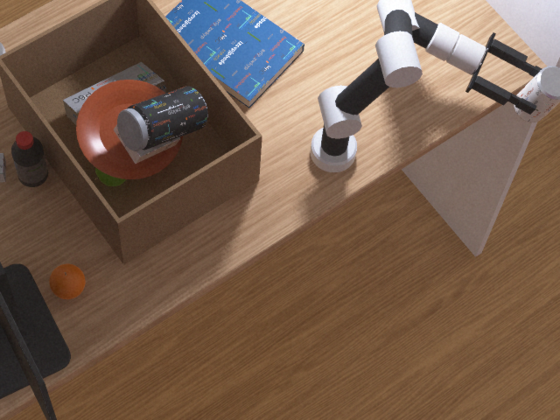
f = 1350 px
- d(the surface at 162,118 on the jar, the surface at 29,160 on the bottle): 0.26 meters.
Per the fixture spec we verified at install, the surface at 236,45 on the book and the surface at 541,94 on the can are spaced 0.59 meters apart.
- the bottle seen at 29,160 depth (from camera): 2.4 meters.
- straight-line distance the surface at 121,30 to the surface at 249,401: 1.05 meters.
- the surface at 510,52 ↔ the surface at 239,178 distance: 0.55 meters.
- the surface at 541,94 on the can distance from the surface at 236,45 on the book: 0.59 meters.
